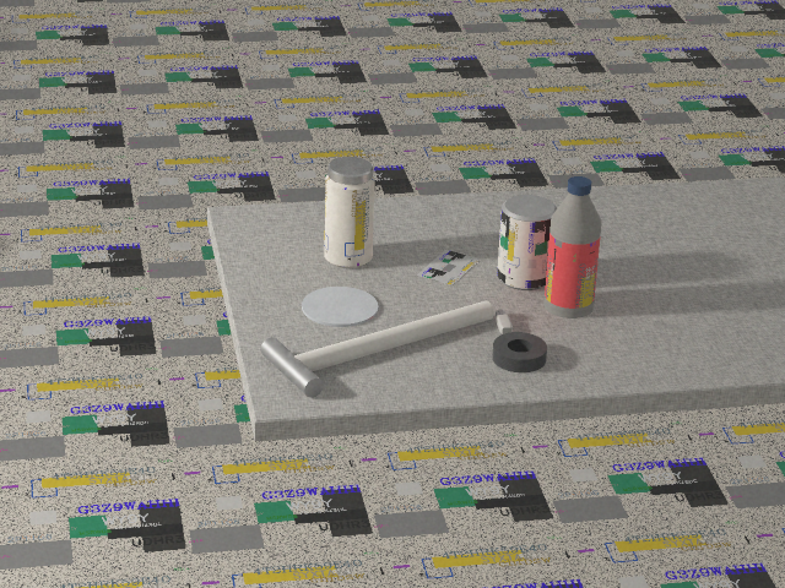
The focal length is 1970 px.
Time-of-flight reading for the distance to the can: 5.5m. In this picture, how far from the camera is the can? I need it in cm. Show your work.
Distance ≈ 550.0 cm (your figure)
There's nothing to calculate: the depth is 550.0 cm.
